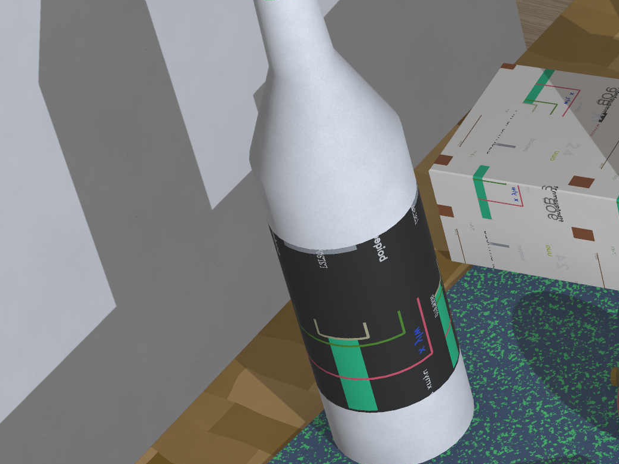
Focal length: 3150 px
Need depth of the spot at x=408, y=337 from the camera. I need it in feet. 5.1 feet.
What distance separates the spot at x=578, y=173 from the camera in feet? 5.4 feet.
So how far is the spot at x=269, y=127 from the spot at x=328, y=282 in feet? 0.3 feet.
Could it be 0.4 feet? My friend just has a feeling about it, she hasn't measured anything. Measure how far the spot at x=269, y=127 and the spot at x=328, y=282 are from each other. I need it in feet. 0.3 feet.
